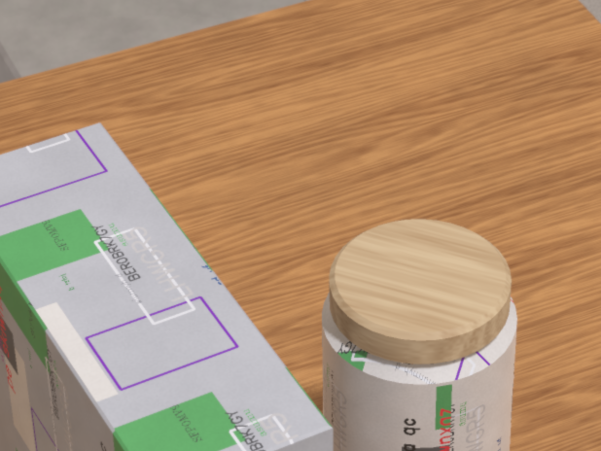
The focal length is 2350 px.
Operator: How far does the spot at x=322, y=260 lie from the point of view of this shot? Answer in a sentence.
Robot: It's 40.8 inches away.
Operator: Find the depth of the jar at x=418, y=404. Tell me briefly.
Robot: 32 inches or so.
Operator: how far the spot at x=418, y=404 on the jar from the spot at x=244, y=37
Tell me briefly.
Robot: About 15.5 inches apart.
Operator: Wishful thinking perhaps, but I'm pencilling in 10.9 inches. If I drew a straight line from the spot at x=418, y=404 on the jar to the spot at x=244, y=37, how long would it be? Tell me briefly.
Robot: Roughly 15.5 inches.
